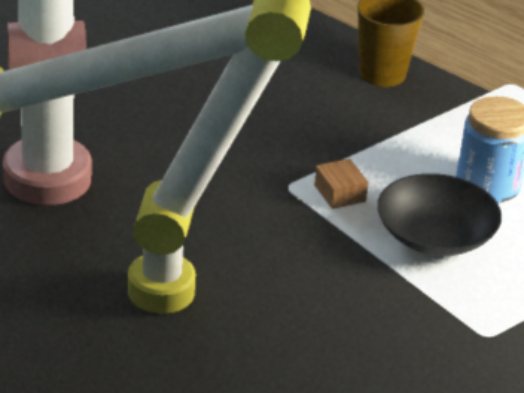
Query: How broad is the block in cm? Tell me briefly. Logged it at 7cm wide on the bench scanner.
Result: The span of the block from edge to edge is 7cm.
